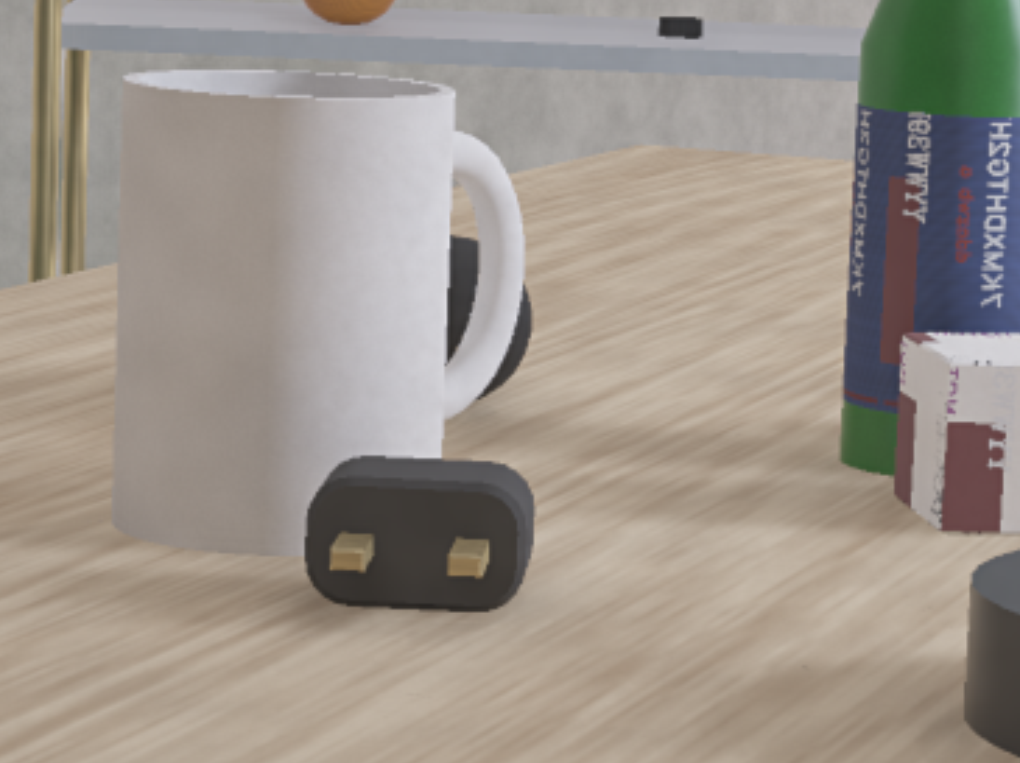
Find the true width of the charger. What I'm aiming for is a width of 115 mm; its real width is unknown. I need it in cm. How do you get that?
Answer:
Depth ≈ 76.5 cm
Opposite edges: (415, 606), (422, 459)
Apparent size = √((422 - 415)² + (606 - 459)²) = 147 px
Focal length ≈ 4020 px
Actual size = depth · apparent size / focal length = 76.5 · 147 / 4020 = 2.8 cm
